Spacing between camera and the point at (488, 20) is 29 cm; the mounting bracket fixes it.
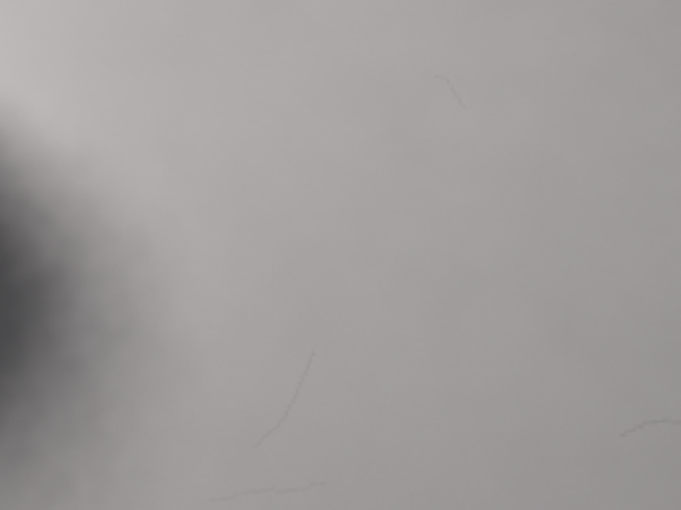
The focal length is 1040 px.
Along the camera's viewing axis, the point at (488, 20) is 29 cm out.
